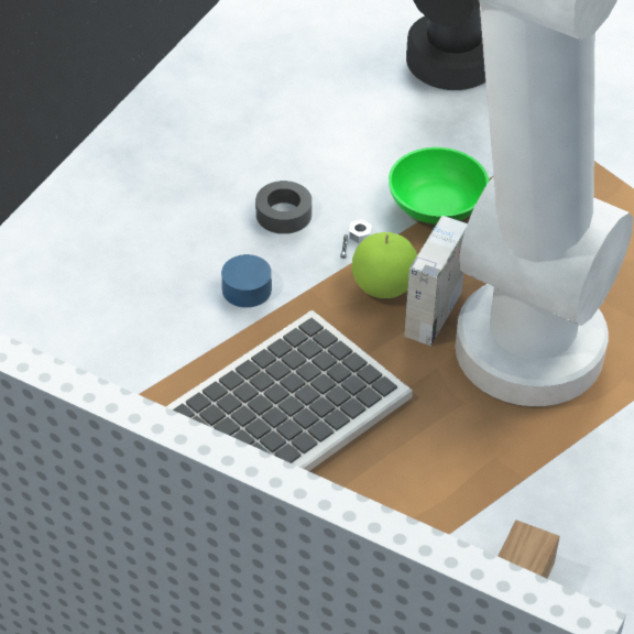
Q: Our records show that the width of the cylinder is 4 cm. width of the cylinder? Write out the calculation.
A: Actual span ≈ 4.0 cm (from the question)
Answer: 4.0 cm
